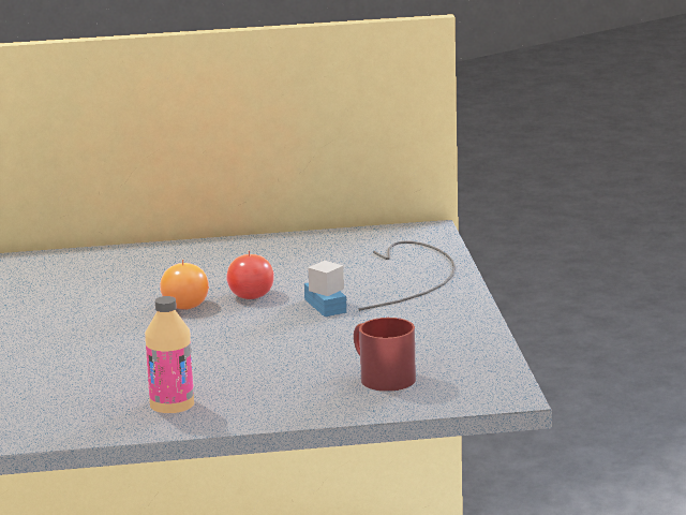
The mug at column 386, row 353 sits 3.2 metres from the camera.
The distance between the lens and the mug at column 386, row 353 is 3.2 metres.
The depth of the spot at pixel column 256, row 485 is 4.04 metres.
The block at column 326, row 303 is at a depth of 3.49 metres.
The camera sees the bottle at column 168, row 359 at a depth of 3.14 metres.
